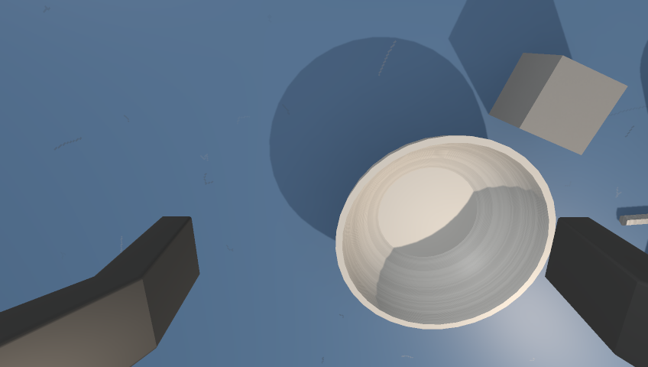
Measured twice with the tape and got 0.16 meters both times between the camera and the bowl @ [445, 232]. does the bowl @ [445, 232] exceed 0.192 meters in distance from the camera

No.

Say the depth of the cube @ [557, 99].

About 0.12 meters.

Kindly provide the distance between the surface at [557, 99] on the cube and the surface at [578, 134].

About 0.015 meters.

